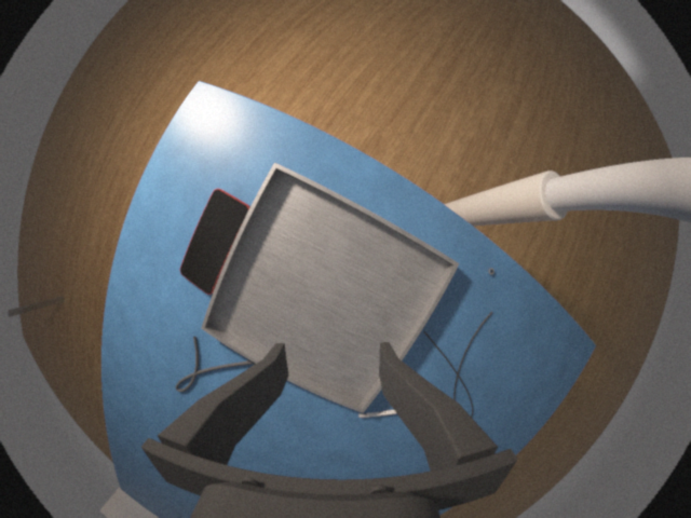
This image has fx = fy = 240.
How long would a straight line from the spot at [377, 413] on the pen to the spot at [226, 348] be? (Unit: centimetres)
27.7
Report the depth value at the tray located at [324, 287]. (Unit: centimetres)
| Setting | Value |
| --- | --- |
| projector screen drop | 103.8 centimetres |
33.7
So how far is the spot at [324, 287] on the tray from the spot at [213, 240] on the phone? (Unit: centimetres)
18.3
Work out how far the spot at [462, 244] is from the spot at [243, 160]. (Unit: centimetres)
35.4
